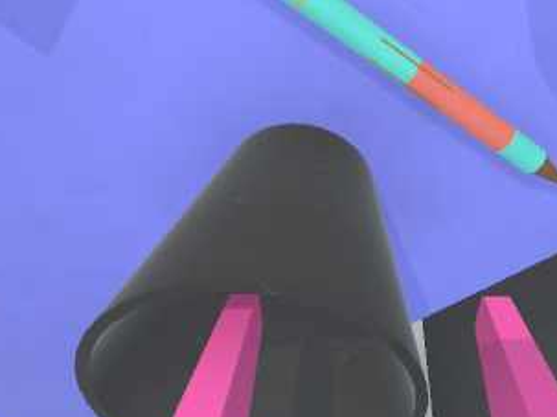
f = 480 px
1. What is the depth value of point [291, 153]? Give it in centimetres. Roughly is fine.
15 cm
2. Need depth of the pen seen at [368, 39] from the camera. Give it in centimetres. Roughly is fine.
14 cm
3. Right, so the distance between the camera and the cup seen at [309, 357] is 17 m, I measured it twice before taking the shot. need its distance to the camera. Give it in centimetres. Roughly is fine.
It looks closer to 17 cm, so I'd double-check that 17 m.
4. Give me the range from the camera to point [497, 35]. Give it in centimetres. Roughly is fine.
14 cm
